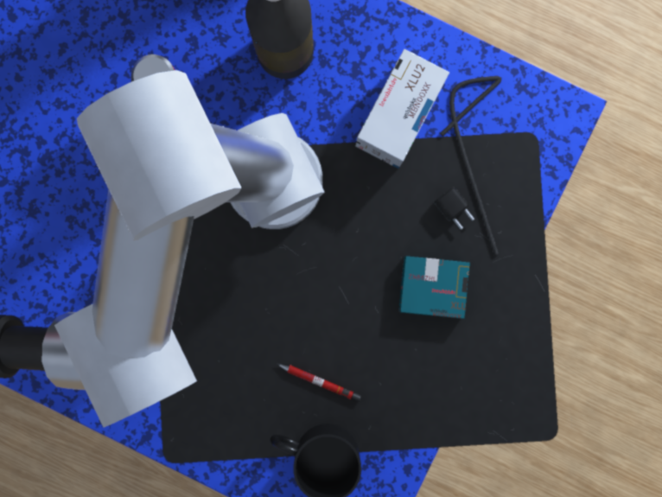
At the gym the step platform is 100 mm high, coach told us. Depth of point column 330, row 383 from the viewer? 1297 mm.
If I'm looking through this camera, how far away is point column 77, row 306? 1308 mm.
